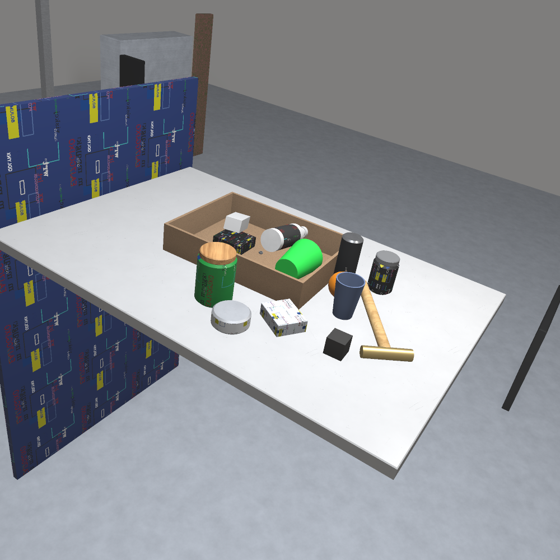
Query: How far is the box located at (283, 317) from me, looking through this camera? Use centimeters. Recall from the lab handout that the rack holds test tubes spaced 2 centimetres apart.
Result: 121.9 centimetres
